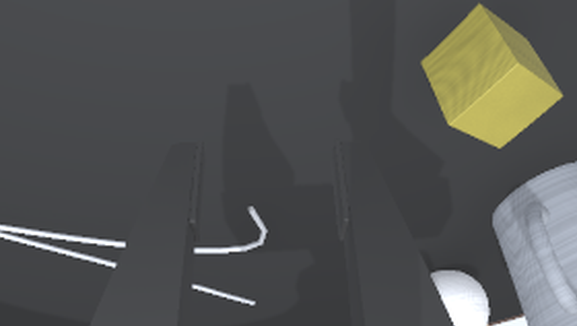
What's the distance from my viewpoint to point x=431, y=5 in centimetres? 16.3
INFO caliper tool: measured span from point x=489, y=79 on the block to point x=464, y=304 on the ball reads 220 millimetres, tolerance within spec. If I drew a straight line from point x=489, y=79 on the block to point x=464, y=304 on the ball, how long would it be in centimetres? 22
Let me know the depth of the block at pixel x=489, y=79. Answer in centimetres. 15.1
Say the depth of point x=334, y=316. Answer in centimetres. 41.9
